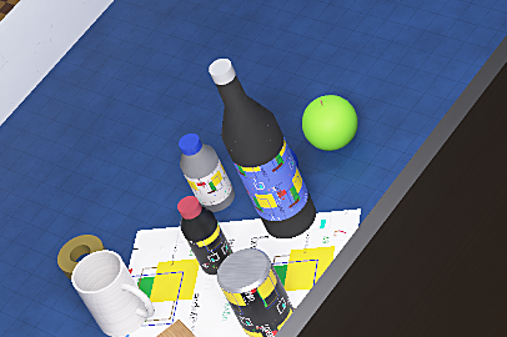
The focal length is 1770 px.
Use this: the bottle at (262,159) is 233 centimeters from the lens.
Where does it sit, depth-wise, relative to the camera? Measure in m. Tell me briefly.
Depth: 2.33 m.
